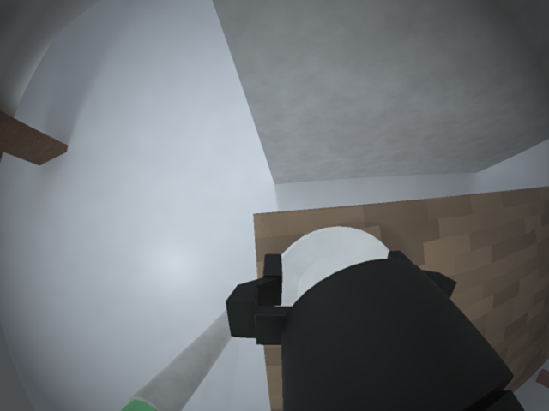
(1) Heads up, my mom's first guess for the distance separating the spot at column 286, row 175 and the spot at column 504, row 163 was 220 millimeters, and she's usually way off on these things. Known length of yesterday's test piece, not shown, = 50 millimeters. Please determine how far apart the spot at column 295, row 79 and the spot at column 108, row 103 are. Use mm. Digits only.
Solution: 1557
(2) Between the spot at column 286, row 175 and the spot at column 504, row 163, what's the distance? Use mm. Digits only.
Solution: 1453
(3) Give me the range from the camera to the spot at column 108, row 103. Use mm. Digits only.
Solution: 1118
